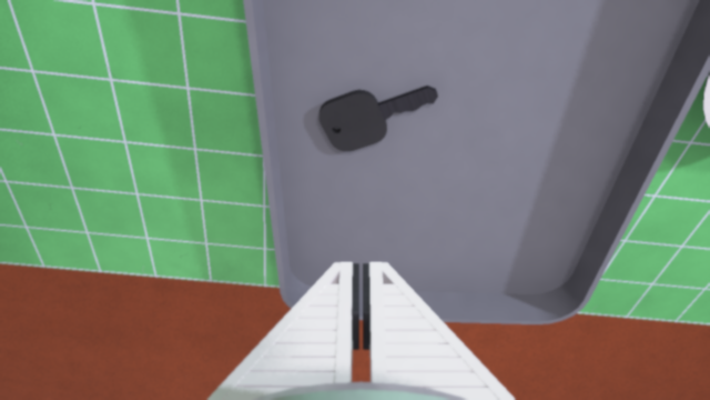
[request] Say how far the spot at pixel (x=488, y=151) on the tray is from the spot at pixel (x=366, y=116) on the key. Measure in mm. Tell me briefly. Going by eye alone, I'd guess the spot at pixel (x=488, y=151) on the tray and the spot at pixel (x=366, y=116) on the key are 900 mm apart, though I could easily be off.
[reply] About 63 mm, straight-line.
